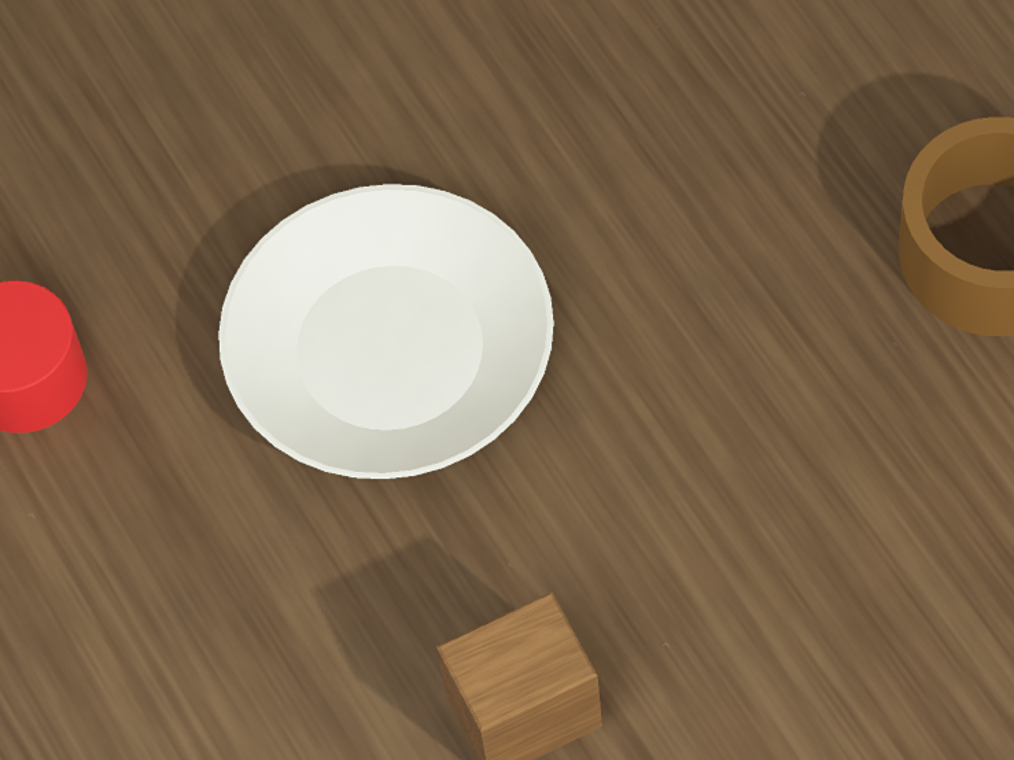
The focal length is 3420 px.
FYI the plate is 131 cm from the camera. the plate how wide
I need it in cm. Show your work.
Distance ≈ 131.0 cm (as stated)
Edge pixels: (220, 331), (552, 331)
Apparent size = 552 - 220 = 332 px
Physical size = distance × apparent size / focal length = 131.0 × 332 / 3420 = 12.7 cm
